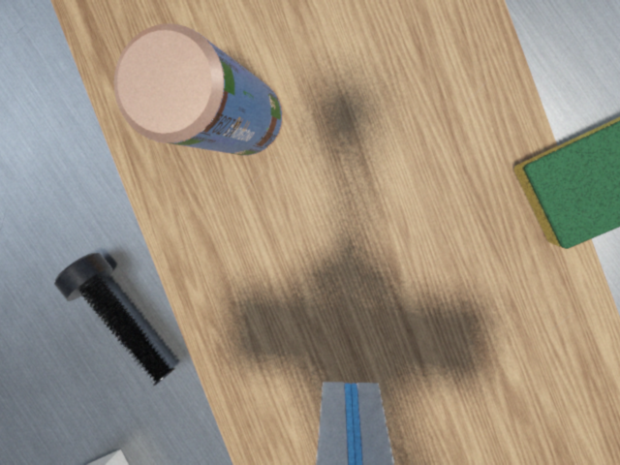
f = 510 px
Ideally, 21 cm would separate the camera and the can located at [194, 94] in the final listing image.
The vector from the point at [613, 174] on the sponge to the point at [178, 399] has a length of 33.2 cm.
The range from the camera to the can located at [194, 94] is 22.7 cm.
